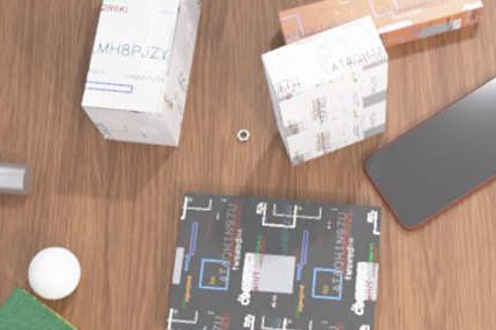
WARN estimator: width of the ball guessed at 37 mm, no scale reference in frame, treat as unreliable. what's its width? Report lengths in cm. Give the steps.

Depth ≈ 96.2 cm
Endpoints: (36, 291), (73, 254)
Apparent size = √((73 − 36)² + (291 − 254)²) = 52 px
Focal length ≈ 1150 px
Real size = depth × apparent size / focal length = 96.2 × 52 / 1150 = 4.3 cm
